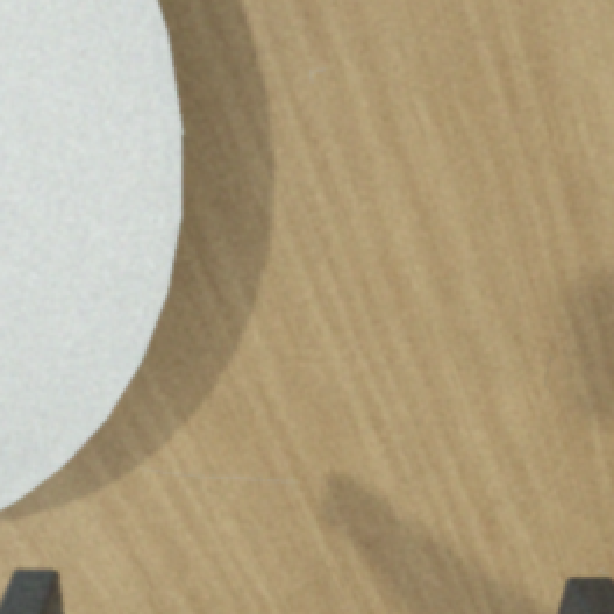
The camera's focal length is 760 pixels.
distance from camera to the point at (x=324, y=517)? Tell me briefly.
Around 19.8 centimetres.

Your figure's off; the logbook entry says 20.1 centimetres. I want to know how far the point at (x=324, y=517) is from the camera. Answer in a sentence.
That's given as 20.1 centimetres.

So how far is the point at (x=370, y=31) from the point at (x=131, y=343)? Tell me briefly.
8.1 centimetres

